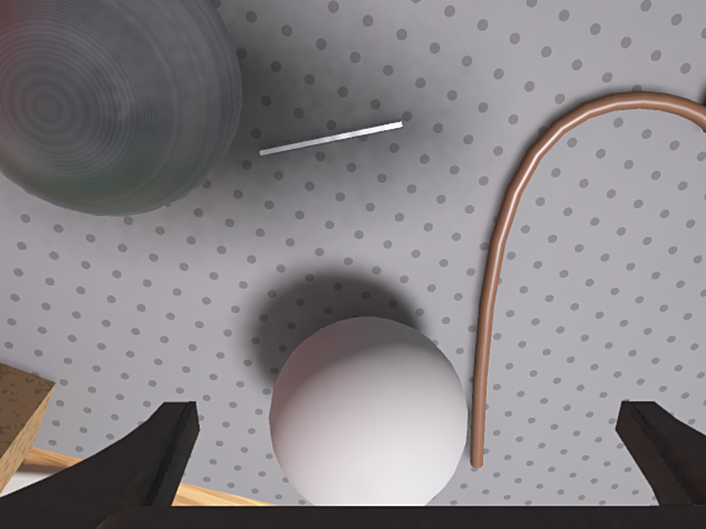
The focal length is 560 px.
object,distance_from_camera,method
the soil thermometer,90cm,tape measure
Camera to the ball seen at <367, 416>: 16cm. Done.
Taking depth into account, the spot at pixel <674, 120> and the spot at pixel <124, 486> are 19cm apart.
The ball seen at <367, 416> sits 16cm from the camera.
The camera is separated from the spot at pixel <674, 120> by 19cm.
